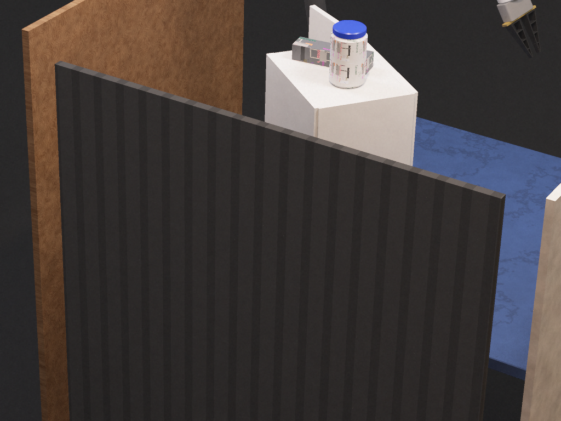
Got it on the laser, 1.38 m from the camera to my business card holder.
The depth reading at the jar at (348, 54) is 3.88 m.
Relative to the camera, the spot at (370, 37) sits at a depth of 7.28 m.
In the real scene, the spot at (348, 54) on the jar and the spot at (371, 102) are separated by 0.12 m, point to point.
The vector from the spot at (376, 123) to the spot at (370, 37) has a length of 3.41 m.
